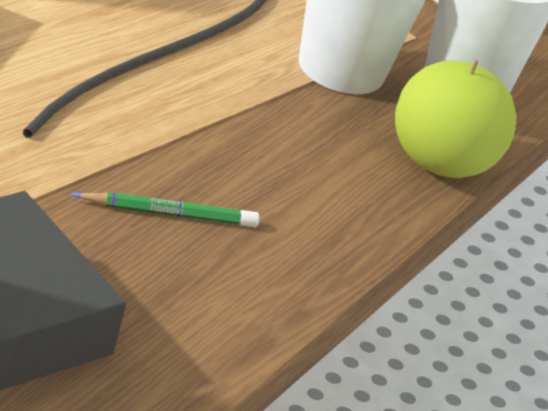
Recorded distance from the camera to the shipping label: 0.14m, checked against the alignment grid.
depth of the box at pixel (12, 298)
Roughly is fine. 0.97m.
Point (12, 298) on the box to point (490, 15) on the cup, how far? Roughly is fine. 0.42m.
